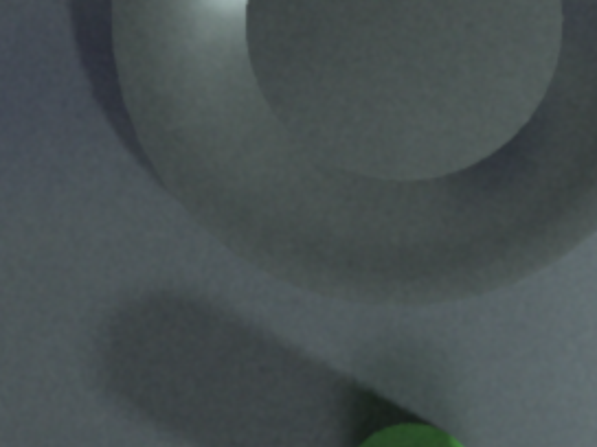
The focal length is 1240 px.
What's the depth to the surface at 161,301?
0.381 meters

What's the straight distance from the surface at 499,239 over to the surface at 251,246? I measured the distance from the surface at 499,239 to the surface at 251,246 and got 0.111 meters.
0.111 meters

